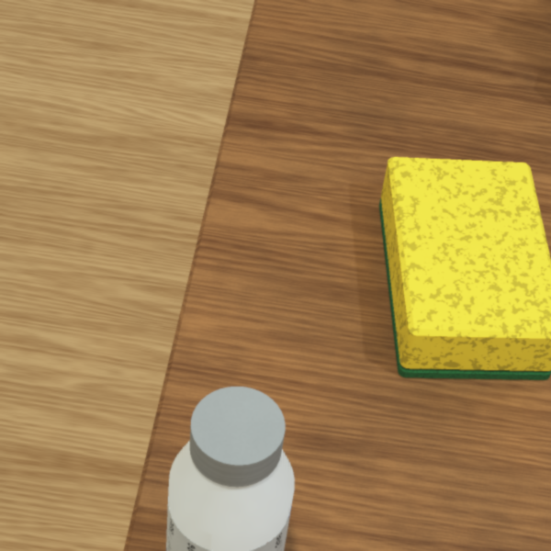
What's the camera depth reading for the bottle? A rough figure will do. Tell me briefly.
I'd say 41 cm.
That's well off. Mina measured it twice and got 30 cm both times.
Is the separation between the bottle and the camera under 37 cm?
Yes
